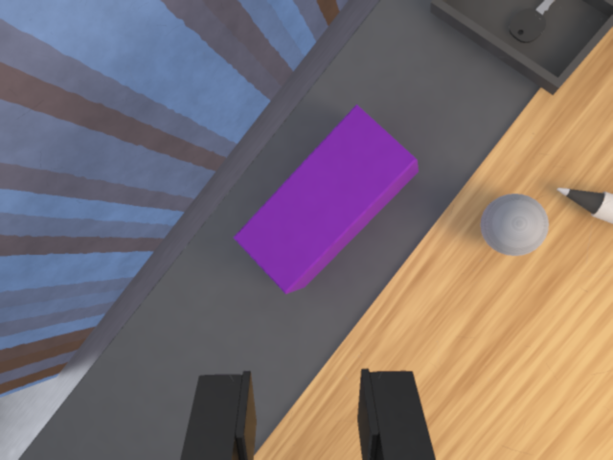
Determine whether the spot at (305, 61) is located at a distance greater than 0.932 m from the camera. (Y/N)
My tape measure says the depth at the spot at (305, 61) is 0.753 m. N
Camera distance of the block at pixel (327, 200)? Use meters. ~0.23 m
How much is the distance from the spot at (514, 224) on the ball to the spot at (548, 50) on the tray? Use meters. ~0.098 m
